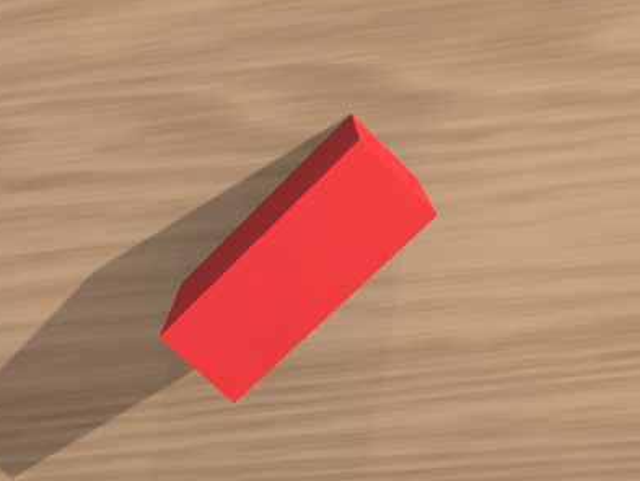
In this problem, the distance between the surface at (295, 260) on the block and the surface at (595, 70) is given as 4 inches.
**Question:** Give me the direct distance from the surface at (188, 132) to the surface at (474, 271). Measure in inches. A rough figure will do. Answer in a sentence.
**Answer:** I get 4 inches.

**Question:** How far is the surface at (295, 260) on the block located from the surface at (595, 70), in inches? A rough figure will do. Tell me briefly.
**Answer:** According to the information above, 4 inches.

